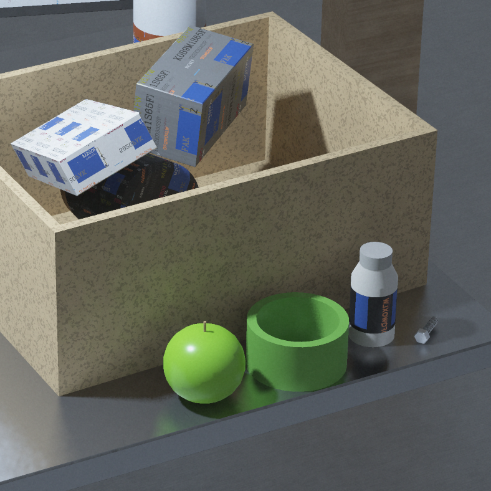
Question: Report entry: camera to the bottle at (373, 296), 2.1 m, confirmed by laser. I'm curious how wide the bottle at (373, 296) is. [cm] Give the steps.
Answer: Depth = 210.0 cm, as given
Edge pixels: (350, 293), (396, 295)
Span in the image = √((396 − 350)² + (295 − 293)²) = 46 px
Focal length ≈ 2280 px
True span = depth × span in the image / focal length = 210.0 × 46 / 2280 = 4.2 cm
